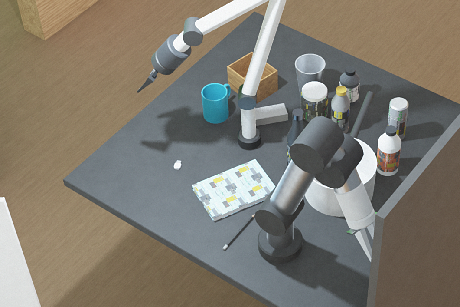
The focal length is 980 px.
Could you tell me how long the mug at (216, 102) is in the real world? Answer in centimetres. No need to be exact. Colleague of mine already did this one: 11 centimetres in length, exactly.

That's given as 11 centimetres.

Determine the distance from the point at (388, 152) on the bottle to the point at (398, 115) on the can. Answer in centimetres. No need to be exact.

Straight line: 13 centimetres.

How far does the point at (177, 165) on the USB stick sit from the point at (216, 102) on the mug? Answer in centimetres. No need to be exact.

Straight line: 20 centimetres.

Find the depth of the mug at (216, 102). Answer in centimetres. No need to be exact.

The depth is 267 centimetres.

